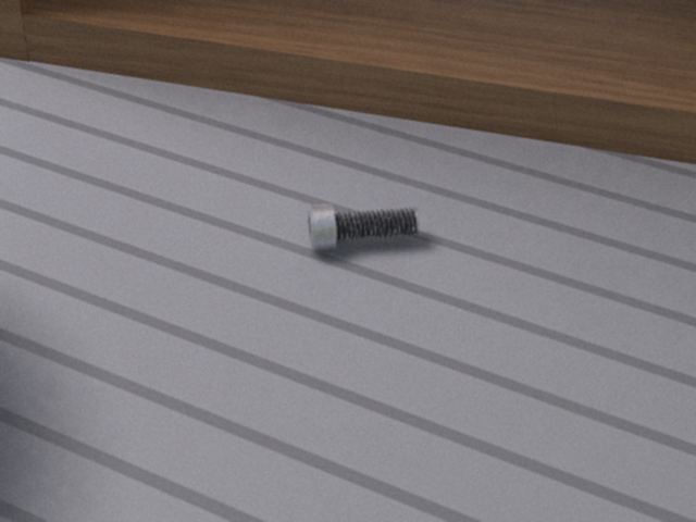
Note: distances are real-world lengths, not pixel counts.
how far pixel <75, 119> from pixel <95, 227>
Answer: 5.9 cm
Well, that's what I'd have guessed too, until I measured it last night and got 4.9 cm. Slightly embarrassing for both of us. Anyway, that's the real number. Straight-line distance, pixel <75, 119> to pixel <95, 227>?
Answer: 4.9 cm
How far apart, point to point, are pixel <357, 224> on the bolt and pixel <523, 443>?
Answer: 6.8 cm
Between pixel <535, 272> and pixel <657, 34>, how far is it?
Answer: 9.4 cm
